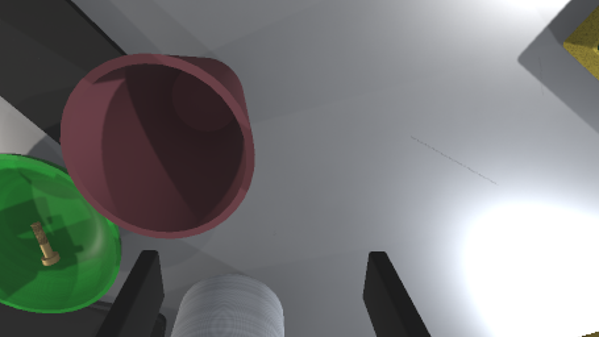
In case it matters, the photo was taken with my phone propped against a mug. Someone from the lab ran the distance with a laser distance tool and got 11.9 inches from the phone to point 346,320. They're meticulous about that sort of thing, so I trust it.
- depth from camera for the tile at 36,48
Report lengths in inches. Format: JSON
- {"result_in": 7.9}
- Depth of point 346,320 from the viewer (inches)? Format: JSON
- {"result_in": 11.9}
